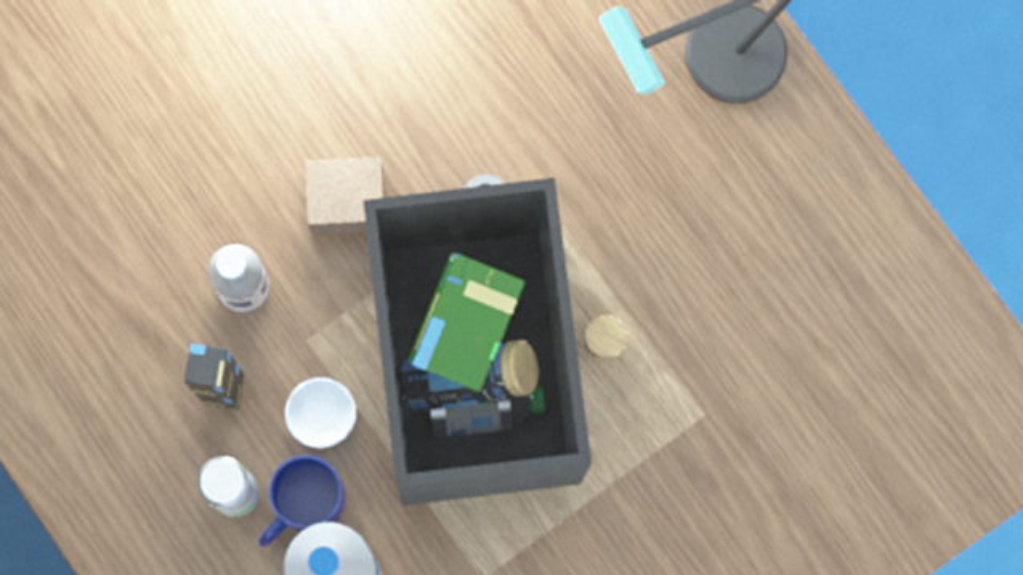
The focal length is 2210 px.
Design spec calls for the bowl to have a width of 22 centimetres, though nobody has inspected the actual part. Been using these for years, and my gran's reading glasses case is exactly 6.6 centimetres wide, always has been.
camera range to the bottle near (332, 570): 214 centimetres
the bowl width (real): 8 centimetres
